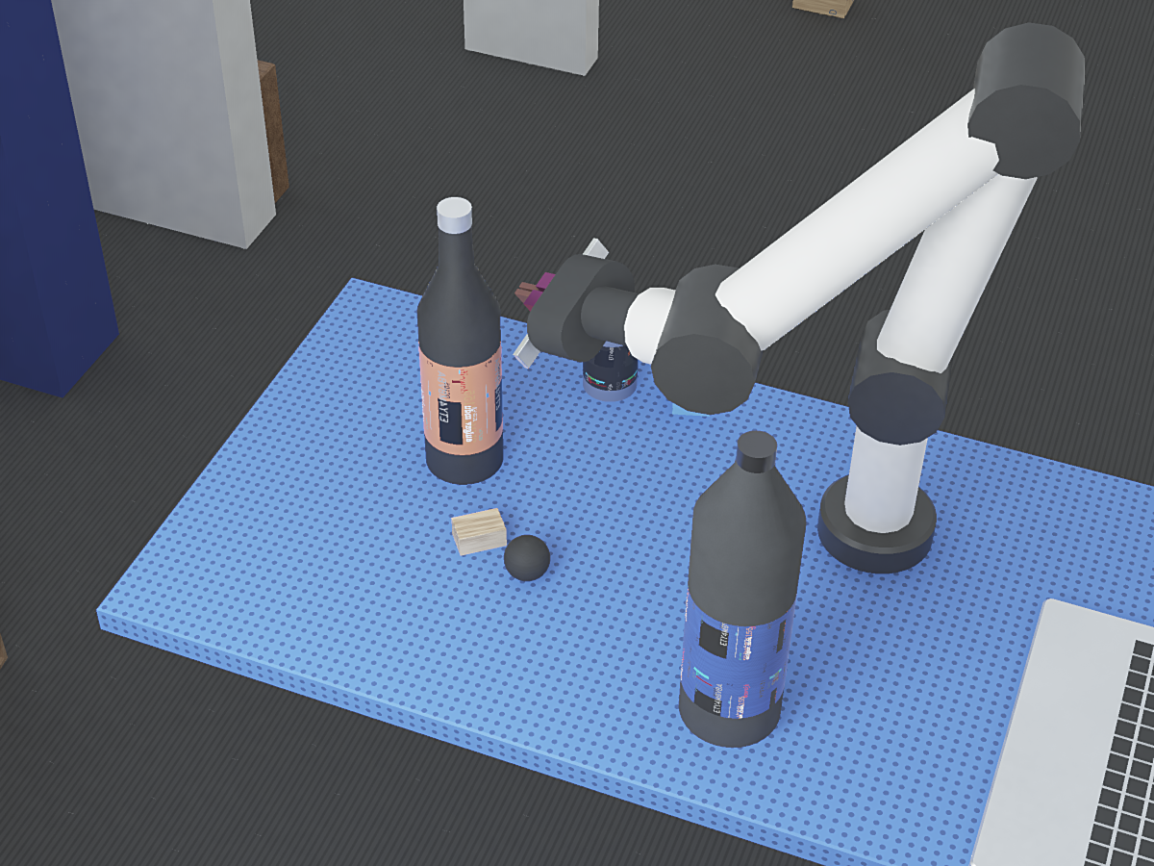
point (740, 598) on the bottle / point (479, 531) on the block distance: 1.2 ft
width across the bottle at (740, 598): 0.3 ft
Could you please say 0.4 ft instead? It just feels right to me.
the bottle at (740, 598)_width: 0.3 ft
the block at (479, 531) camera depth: 5.7 ft
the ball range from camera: 5.5 ft
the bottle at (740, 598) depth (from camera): 4.8 ft
